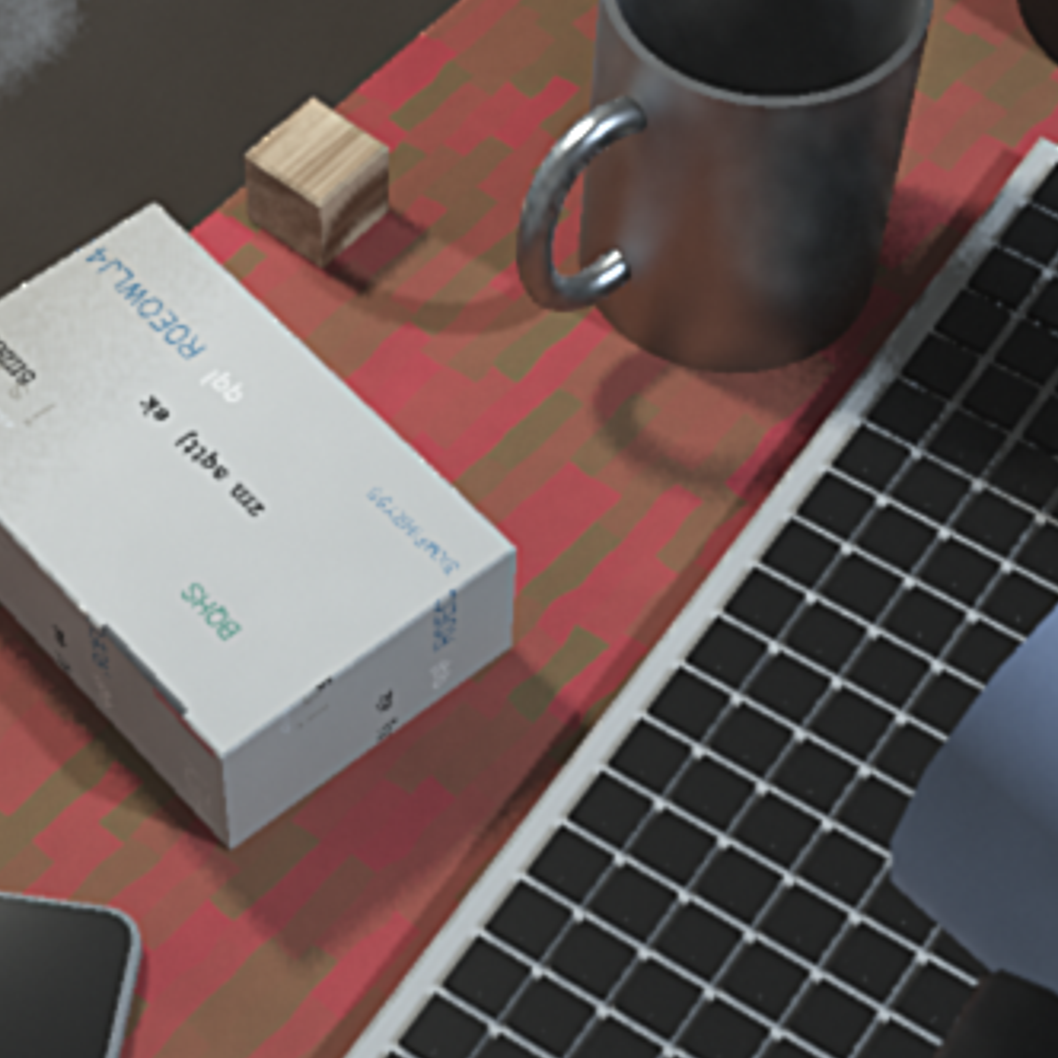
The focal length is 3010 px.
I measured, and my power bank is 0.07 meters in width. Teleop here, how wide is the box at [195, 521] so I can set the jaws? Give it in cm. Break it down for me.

Distance ≈ 79.0 cm
Edge pixels: (46, 646), (336, 378)
Apparent size = √((336 − 46)² + (646 − 378)²) = 395 px
Physical size = distance × apparent size / focal length = 79.0 × 395 / 3010 = 10.4 cm
